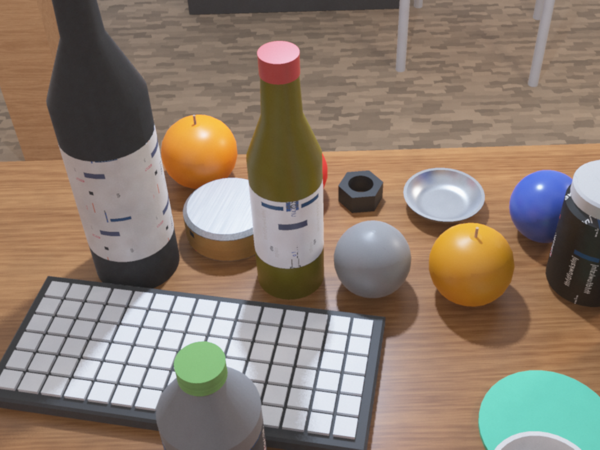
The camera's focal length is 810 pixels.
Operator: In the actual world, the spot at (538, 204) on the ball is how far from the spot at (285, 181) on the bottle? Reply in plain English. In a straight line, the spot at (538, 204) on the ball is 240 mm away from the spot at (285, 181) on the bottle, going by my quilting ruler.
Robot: The distance from the spot at (538, 204) on the ball to the spot at (285, 181) on the bottle is 240 mm.
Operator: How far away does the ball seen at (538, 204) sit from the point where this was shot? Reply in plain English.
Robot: Seen from the camera, the ball seen at (538, 204) lies at a depth of 709 mm.
